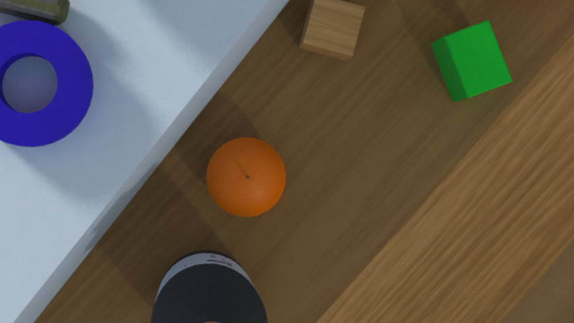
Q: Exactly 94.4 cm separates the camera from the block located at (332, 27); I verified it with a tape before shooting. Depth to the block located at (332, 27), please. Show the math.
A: Distance from the camera ~ 94.4 cm (from the question)
There's nothing to calculate: the depth is 94.4 cm.
